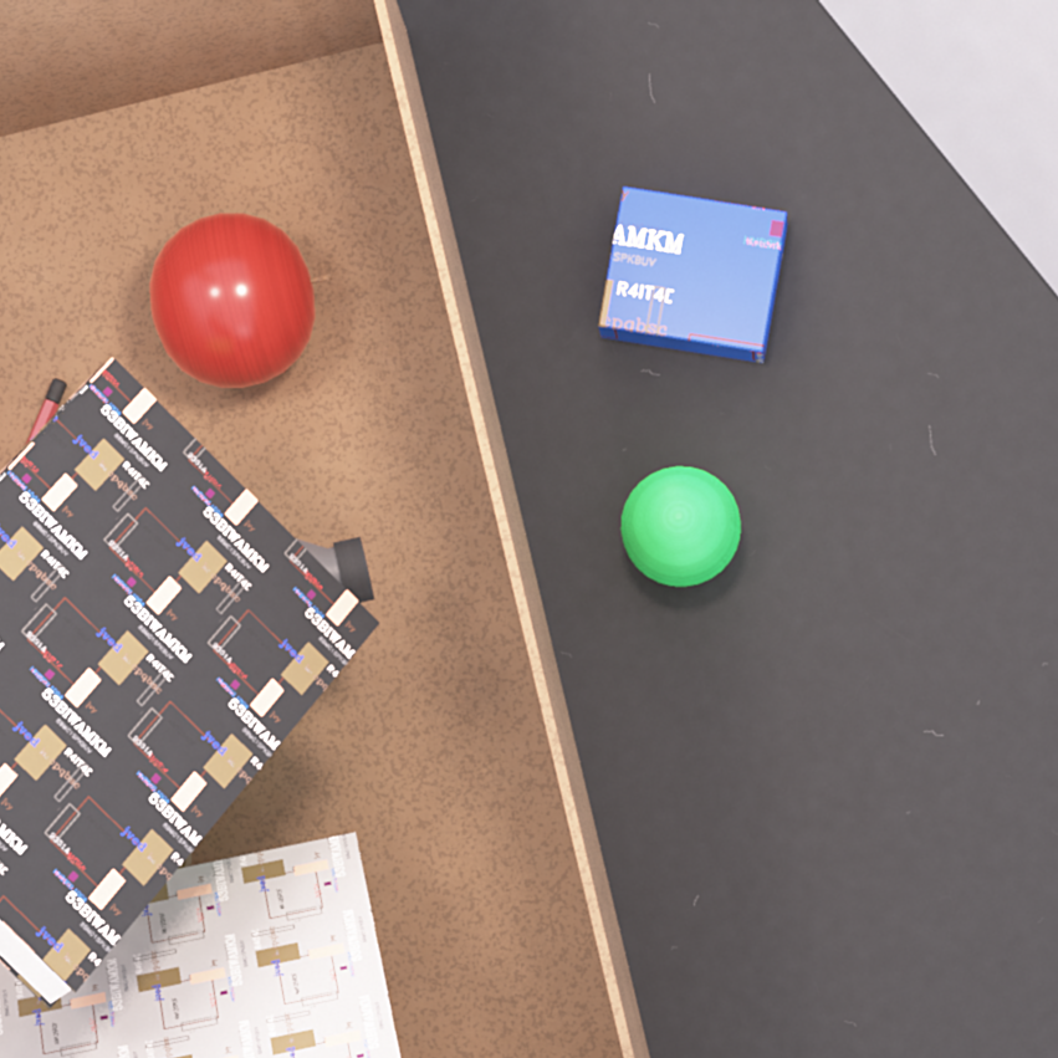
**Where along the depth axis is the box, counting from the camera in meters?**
Around 2.08m

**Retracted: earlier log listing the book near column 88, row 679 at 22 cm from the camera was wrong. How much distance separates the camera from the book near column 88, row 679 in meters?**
Around 1.86m

